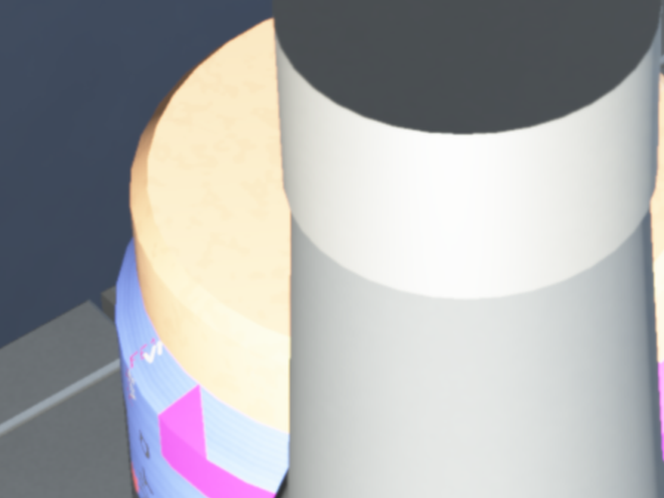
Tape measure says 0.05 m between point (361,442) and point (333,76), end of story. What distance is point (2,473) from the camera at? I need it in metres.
0.92 m
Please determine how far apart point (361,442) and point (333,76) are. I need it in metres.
0.05 m
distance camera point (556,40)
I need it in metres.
0.52 m
